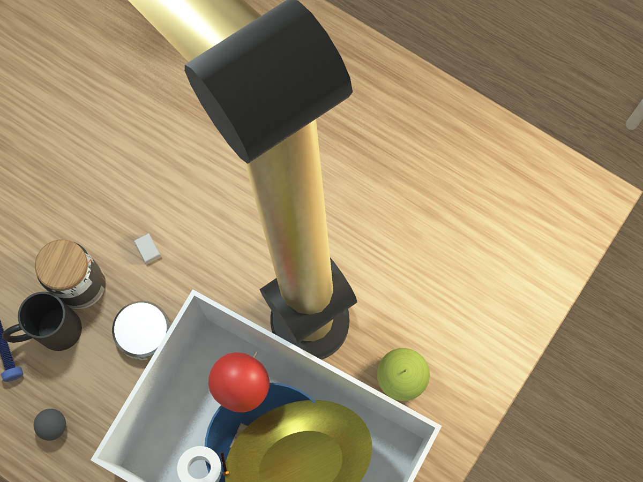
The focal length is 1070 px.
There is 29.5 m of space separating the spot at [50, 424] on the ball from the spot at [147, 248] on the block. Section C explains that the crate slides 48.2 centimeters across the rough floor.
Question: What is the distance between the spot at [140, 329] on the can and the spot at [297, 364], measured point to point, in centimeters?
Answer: 24 centimeters.

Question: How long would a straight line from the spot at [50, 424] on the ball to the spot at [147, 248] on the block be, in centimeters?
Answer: It looks closer to 29.5 centimeters, so I'd double-check that 29.5 m.

